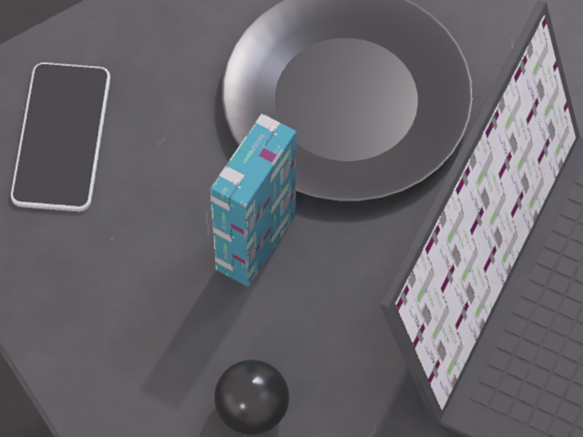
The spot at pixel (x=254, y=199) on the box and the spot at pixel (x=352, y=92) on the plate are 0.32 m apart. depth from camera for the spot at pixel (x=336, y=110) 2.22 m from the camera.
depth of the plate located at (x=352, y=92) The camera is 2.23 m from the plate located at (x=352, y=92).
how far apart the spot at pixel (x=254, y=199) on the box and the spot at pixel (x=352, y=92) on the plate 0.32 m
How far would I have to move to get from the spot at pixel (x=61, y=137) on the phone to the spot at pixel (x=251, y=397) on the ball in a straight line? I get 0.43 m.
